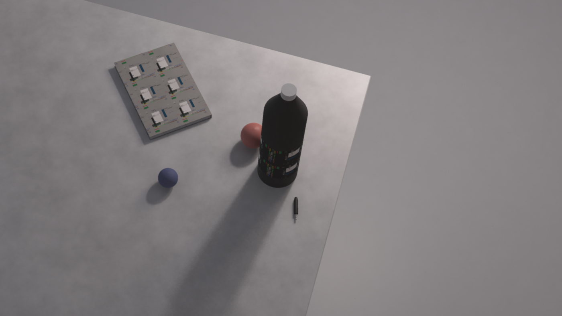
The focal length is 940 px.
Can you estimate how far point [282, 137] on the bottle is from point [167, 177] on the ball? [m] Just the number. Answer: 0.28
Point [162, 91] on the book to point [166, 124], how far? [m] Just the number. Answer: 0.09
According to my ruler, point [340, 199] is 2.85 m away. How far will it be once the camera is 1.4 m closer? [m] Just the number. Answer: 1.45
